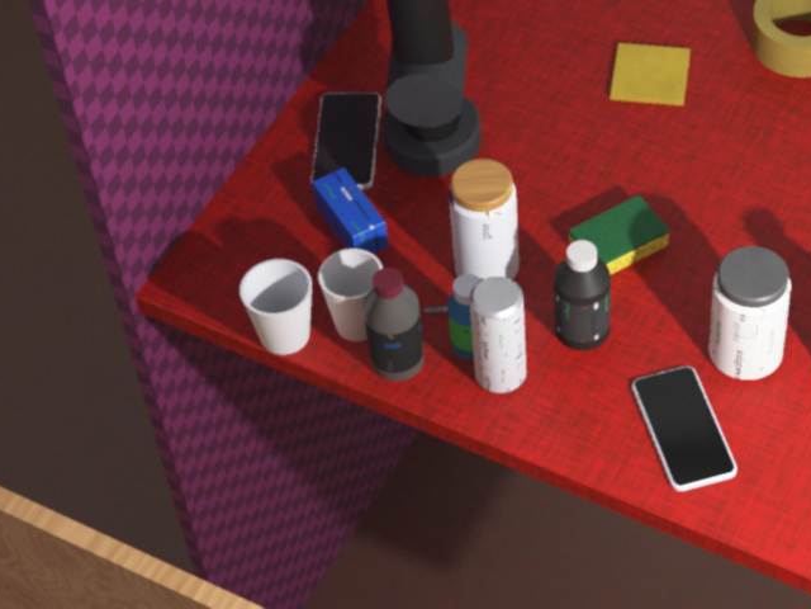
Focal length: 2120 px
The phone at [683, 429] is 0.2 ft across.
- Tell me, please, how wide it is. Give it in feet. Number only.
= 0.2
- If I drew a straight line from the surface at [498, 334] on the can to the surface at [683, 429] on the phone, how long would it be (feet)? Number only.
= 0.6
